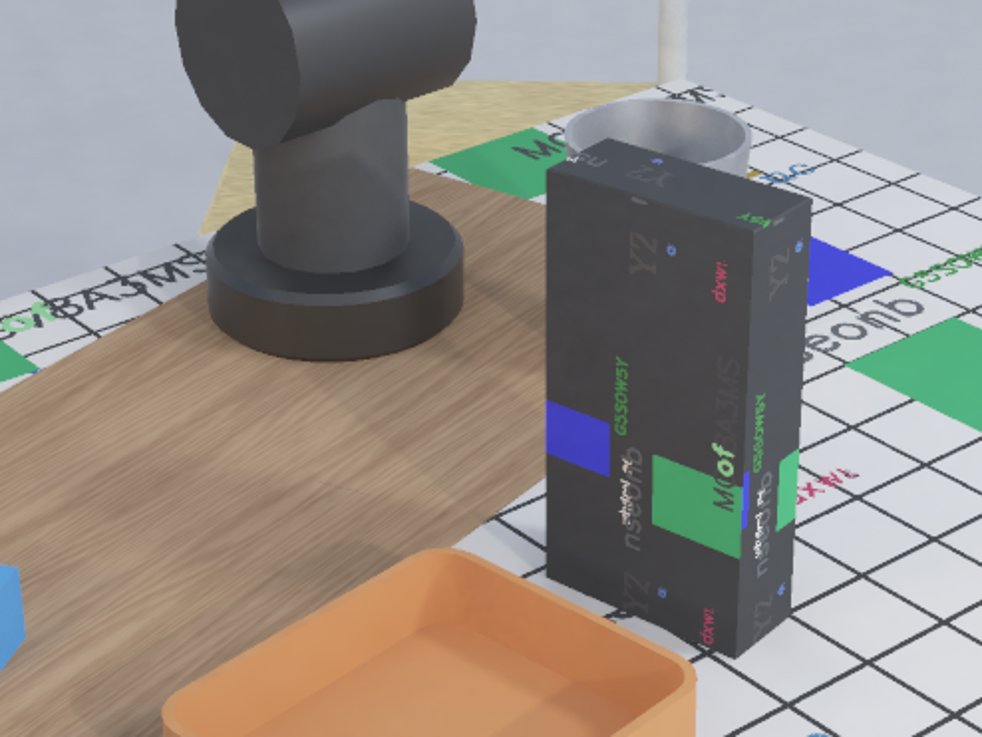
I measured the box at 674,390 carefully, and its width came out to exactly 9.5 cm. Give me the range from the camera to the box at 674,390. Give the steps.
Actual size = 9.5 cm (your figure)
Edges: (547, 391), (799, 405)
Size in the image = √((799 - 547)² + (405 - 391)²) = 252 px
Focal length ≈ 2440 px
Depth = focal length × actual size / size in the image = 2440 × 9.5 / 252 = 92.0 cm
